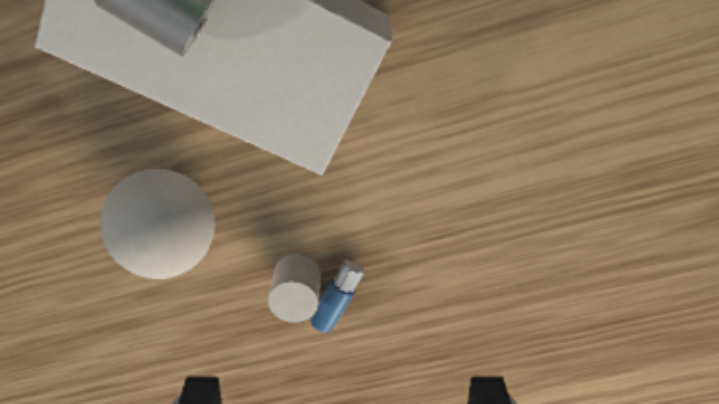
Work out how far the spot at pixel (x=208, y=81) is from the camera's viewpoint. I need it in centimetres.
28.2

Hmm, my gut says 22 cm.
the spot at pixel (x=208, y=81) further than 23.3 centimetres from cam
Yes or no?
yes

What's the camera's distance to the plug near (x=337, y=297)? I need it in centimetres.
37.6

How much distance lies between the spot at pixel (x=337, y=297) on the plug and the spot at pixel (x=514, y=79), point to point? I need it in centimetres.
15.3

